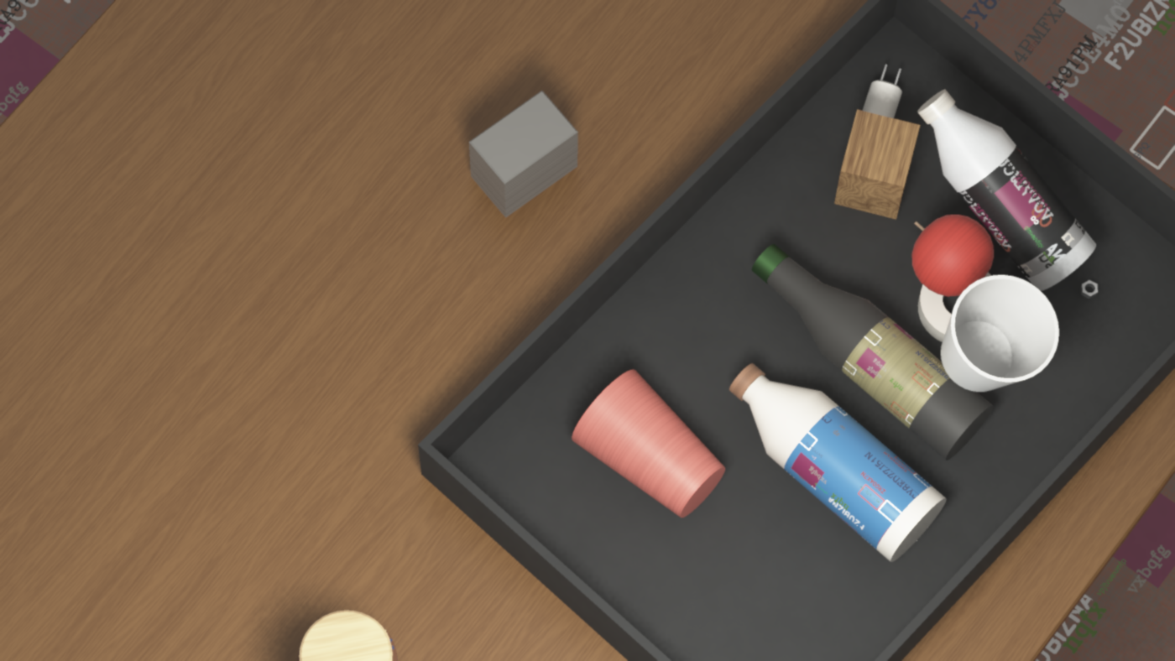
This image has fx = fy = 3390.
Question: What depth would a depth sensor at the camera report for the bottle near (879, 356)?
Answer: approx. 2.81m

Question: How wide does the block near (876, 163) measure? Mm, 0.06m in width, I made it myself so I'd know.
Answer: 0.06m

